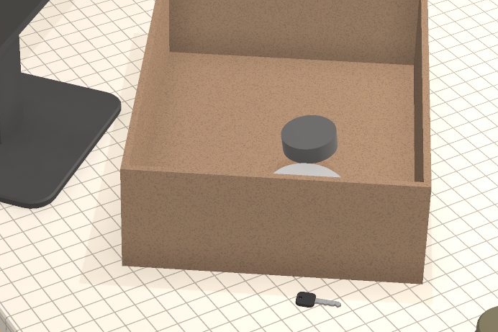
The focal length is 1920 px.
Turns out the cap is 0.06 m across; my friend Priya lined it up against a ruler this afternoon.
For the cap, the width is 0.06 m.
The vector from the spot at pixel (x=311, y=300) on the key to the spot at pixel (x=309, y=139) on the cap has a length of 0.21 m.
